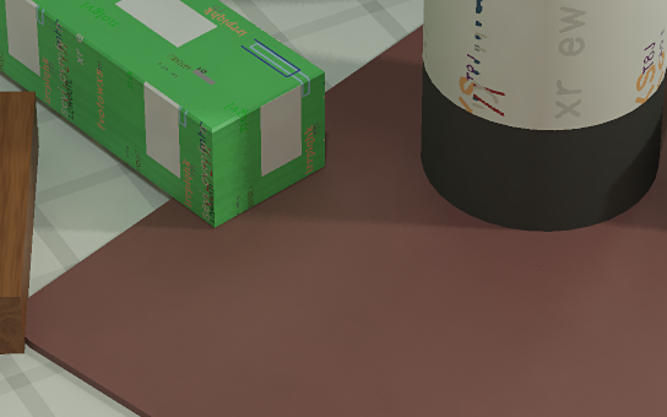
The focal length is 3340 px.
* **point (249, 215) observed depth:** 41.1 inches
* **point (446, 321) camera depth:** 39.6 inches
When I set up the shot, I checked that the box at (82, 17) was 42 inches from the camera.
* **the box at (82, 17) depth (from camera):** 42 inches
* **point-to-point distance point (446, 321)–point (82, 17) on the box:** 6.2 inches
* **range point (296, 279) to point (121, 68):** 3.4 inches
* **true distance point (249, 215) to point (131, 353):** 2.9 inches
